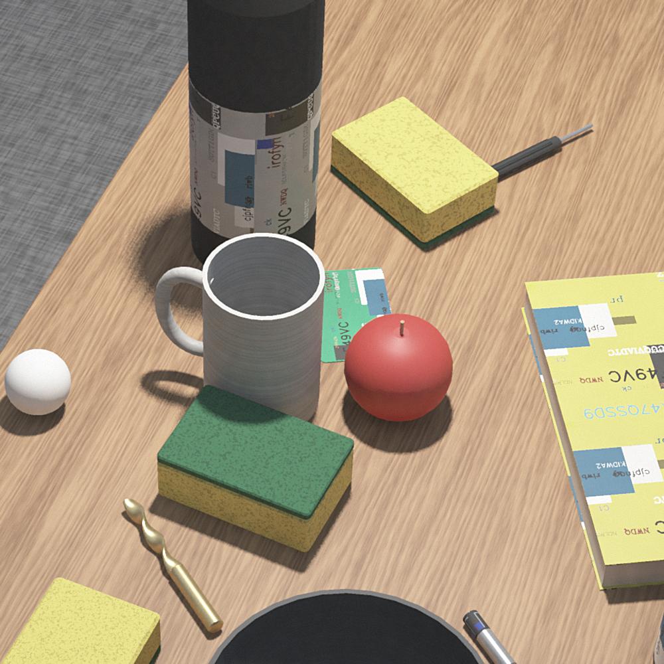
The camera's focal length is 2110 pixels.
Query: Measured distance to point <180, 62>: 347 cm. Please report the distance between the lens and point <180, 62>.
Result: The range from the camera to point <180, 62> is 347 cm.
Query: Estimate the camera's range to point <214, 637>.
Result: Point <214, 637> has a depth from the camera of 160 cm.
